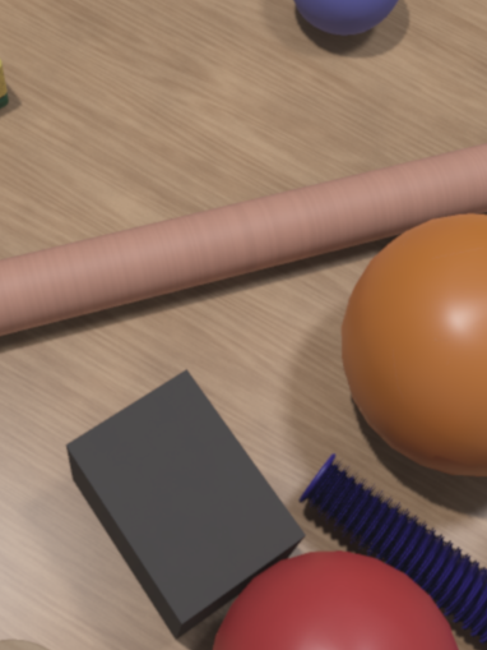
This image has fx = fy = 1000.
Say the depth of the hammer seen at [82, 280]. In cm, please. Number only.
33

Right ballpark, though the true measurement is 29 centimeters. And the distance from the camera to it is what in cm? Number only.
29

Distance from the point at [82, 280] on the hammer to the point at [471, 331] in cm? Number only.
11

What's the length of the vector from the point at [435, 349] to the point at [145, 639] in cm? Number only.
11

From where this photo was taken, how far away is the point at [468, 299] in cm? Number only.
25

